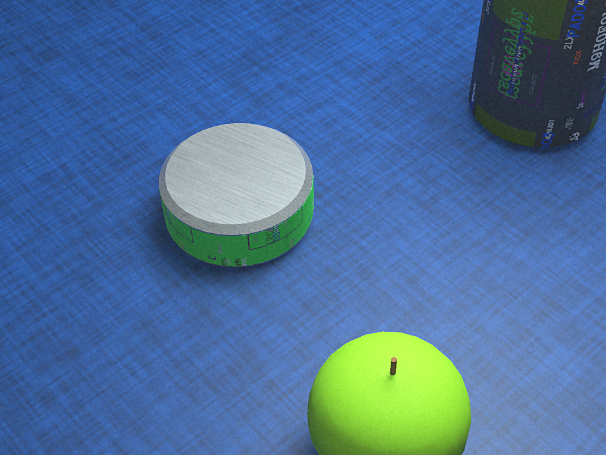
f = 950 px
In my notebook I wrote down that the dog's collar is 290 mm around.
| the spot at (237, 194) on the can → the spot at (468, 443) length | 175 mm |
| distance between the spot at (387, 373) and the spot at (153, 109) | 281 mm |
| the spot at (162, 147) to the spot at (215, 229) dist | 109 mm |
